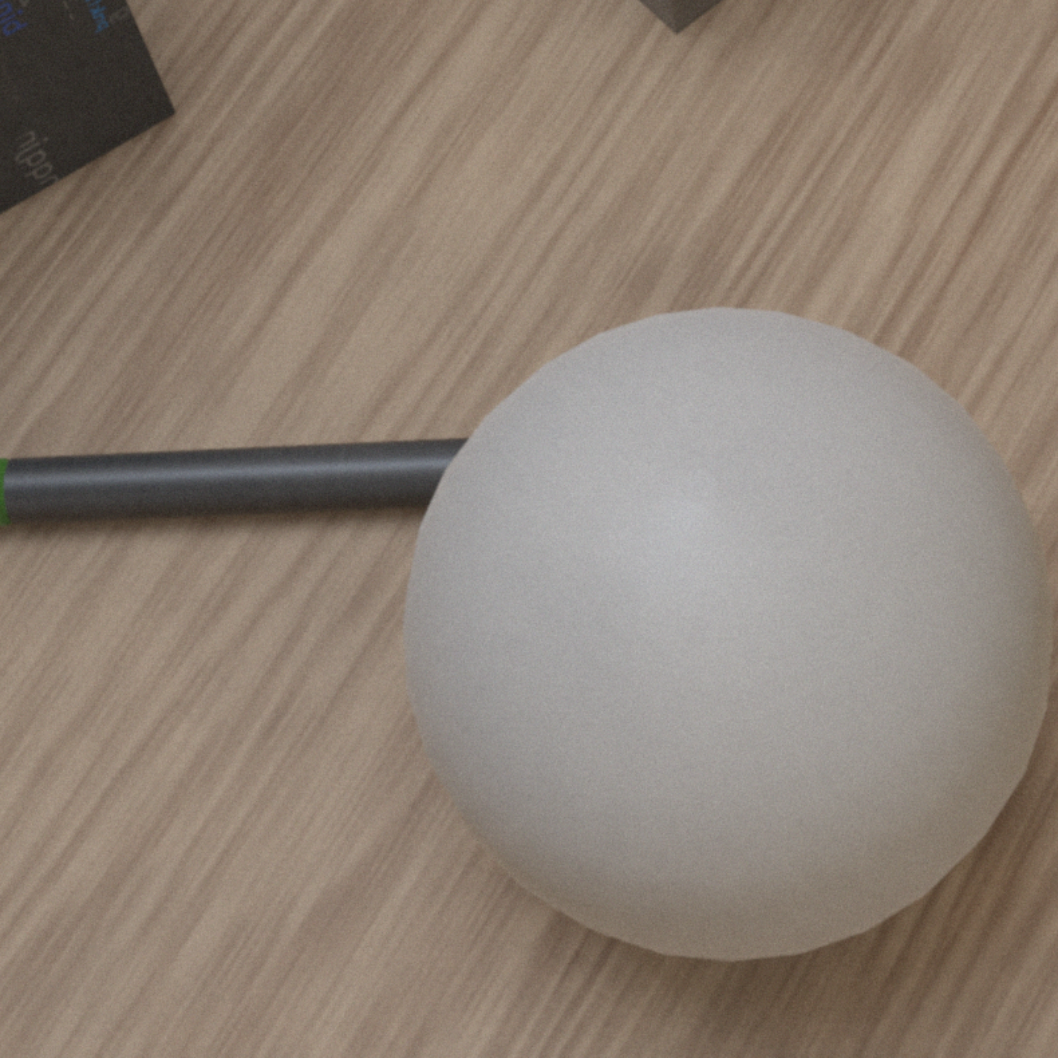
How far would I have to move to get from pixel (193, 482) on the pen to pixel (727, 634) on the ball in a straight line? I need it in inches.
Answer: Around 4.2 in.
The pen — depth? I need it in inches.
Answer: 14.7 in from the camera.
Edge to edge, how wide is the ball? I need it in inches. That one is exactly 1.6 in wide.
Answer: 1.6 in wide.
